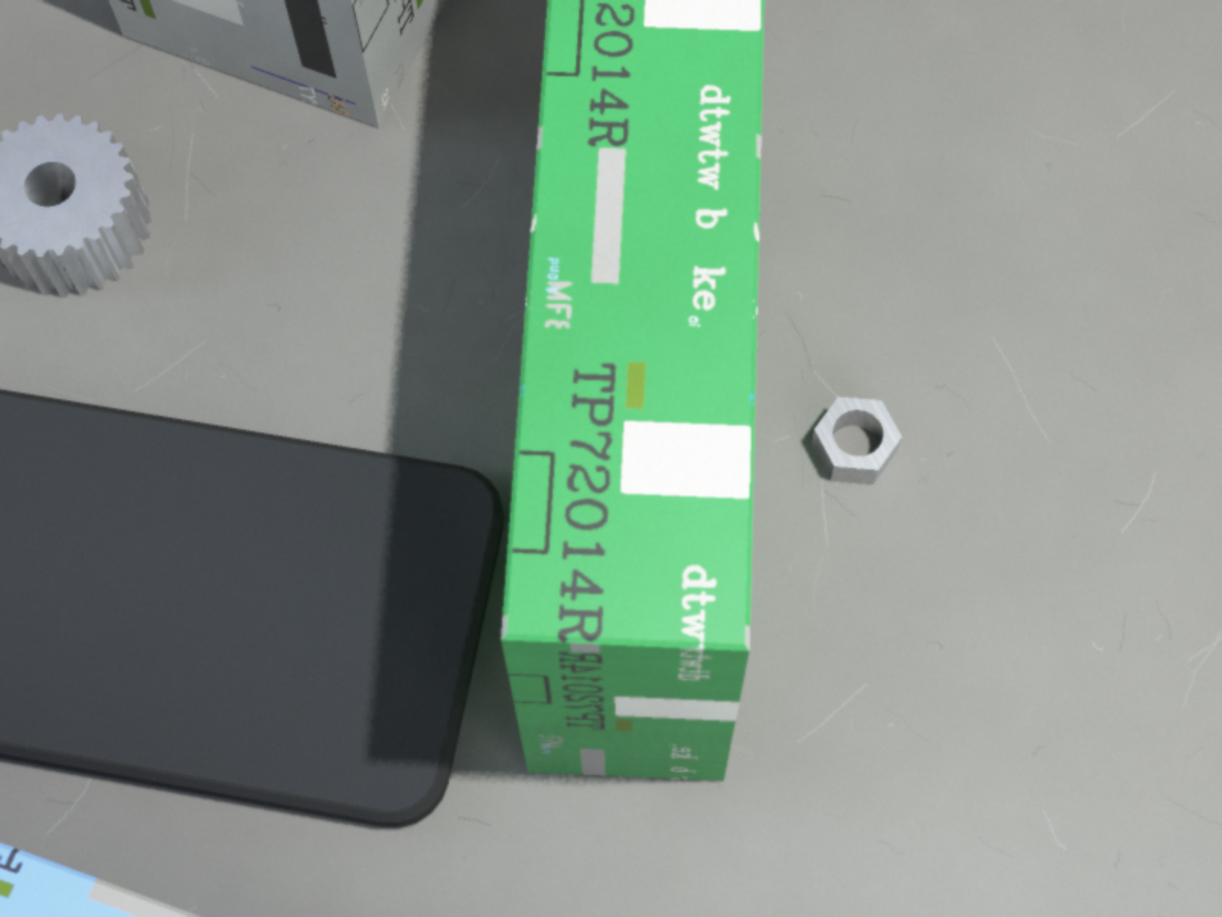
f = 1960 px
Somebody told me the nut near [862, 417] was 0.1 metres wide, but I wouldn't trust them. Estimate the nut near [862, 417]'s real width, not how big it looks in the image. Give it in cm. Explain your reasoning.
Depth ~ 41.5 cm
Endpoints: (813, 436), (899, 444)
Apparent size = sqrt((899 - 813)**2 + (444 - 436)**2) = 86 px
True size = depth * apparent size / focal length = 41.5 * 86 / 1960 = 1.8 cm
